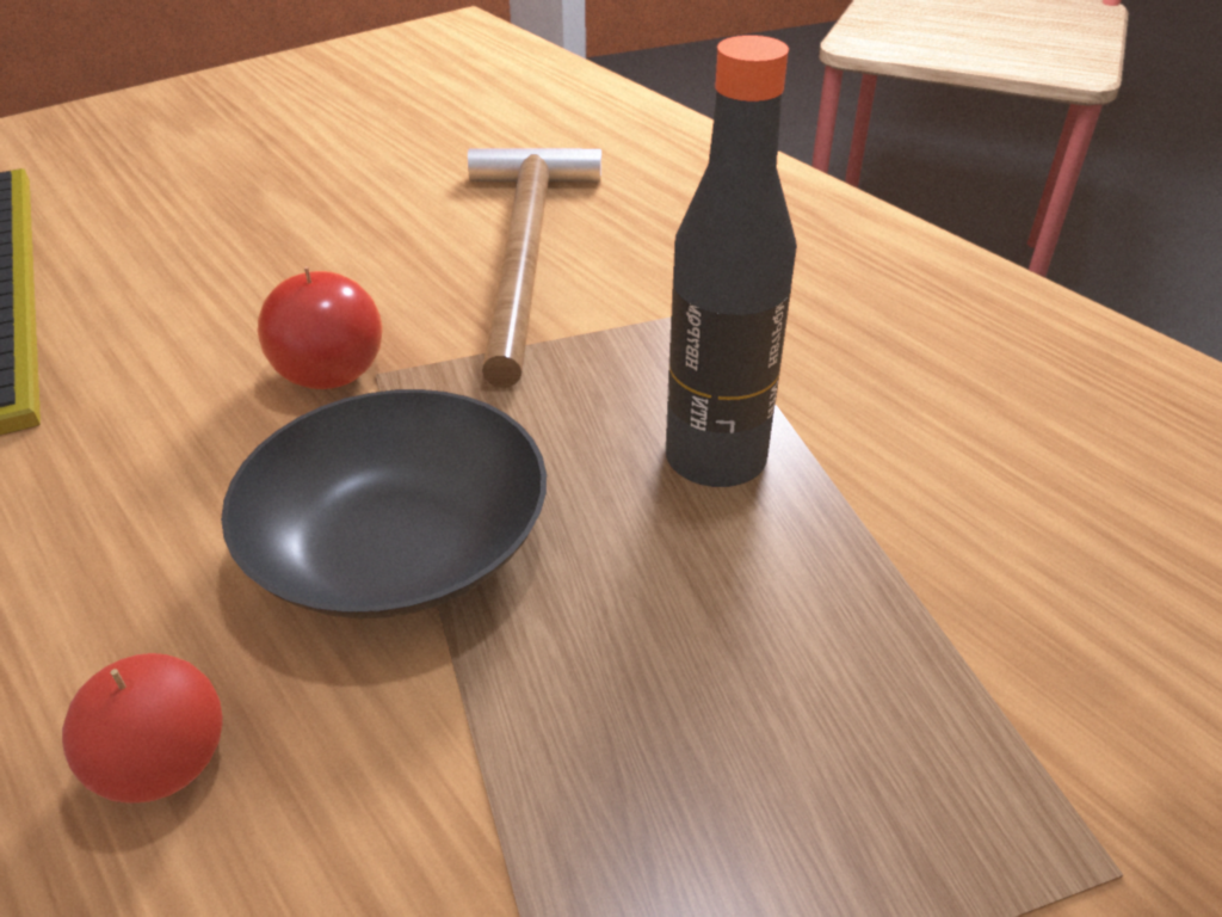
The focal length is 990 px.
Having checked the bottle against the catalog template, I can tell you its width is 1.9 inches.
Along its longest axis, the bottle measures 7.8 inches.
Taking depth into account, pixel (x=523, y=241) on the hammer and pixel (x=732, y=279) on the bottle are 9.4 inches apart.
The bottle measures 1.9 inches across.
